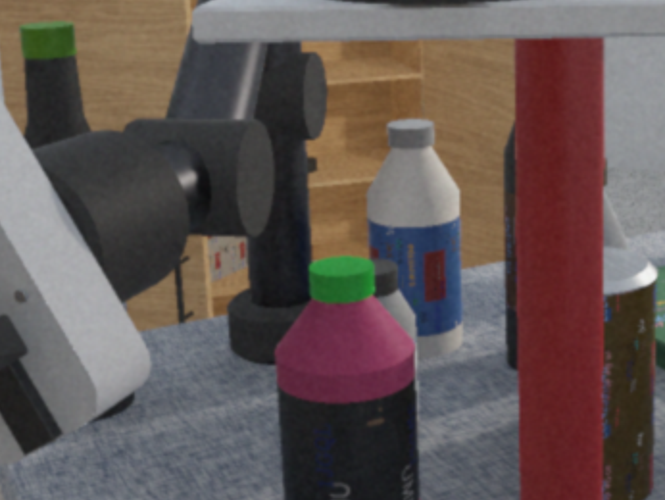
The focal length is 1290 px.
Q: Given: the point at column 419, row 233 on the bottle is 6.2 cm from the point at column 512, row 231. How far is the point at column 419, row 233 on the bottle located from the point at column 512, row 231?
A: 6.2 cm
